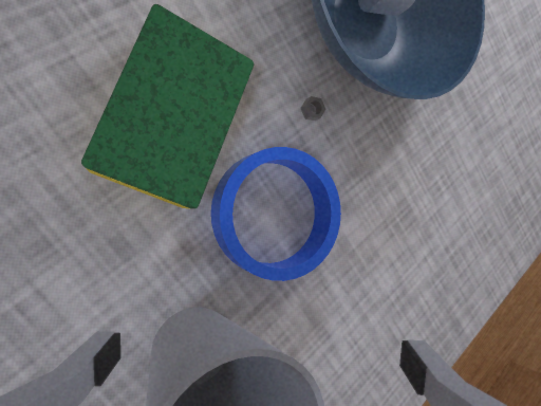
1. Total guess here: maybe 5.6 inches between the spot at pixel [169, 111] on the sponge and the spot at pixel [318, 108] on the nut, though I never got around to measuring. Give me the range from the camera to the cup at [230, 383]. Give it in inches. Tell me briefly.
I'd say 8.8 inches.
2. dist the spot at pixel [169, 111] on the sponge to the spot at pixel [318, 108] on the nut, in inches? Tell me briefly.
Estimated: 5 inches.
